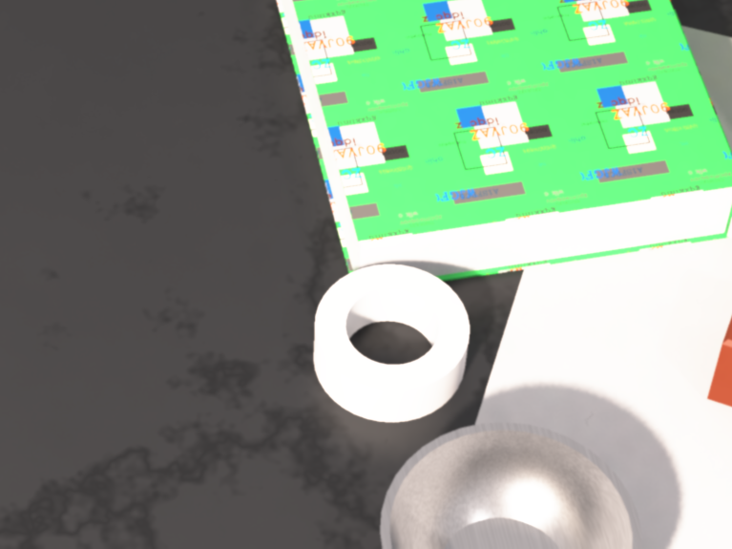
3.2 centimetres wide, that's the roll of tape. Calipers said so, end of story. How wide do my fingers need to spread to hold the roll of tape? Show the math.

Physical span = 3.2 cm (as stated)
There's nothing to calculate: the width is 3.2 cm.
